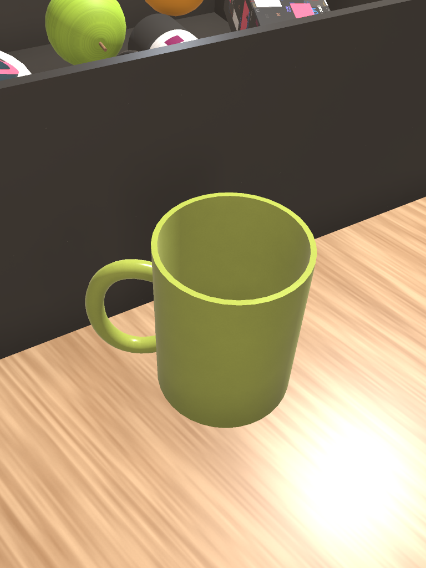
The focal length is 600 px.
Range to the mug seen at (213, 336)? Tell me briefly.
The camera sees the mug seen at (213, 336) at a depth of 28 cm.
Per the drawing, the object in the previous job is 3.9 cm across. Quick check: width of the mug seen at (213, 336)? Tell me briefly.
Measured across, the mug seen at (213, 336) comes to 11.8 cm.
